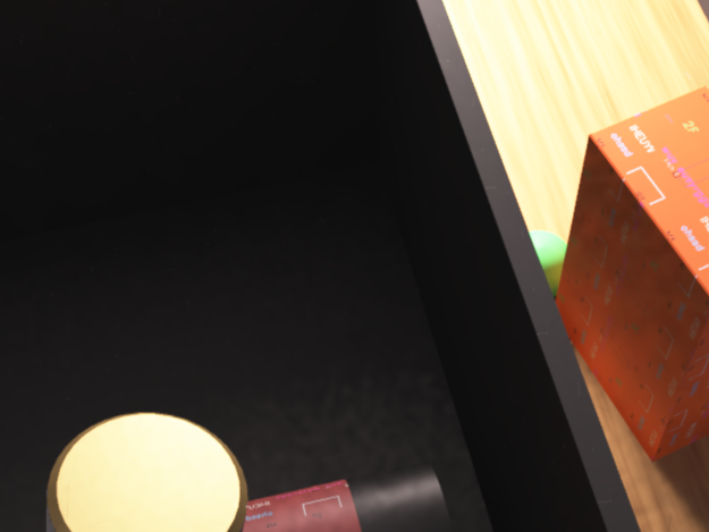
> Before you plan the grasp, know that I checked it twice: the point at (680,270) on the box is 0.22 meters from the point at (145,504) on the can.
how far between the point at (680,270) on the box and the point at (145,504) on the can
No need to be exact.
I get 0.22 meters.
